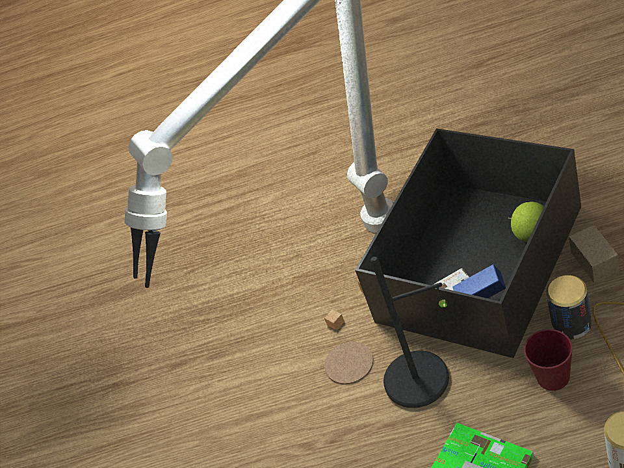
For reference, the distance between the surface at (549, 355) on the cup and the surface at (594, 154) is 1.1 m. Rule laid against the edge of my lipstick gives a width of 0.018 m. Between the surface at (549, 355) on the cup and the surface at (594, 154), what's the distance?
1.1 m

